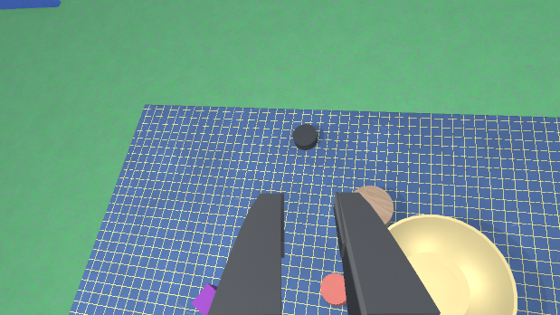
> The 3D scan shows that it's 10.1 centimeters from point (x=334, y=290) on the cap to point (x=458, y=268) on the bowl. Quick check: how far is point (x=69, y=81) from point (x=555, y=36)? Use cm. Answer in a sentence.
A straight line from point (x=69, y=81) to point (x=555, y=36) would be 148.1 centimeters long.
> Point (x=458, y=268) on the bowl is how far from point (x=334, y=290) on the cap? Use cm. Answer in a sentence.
A string stretched from point (x=334, y=290) on the cap to point (x=458, y=268) on the bowl would measure 10.1 centimeters.
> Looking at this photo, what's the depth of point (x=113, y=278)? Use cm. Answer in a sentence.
In camera coordinates, point (x=113, y=278) has a depth of 35.7 centimeters.
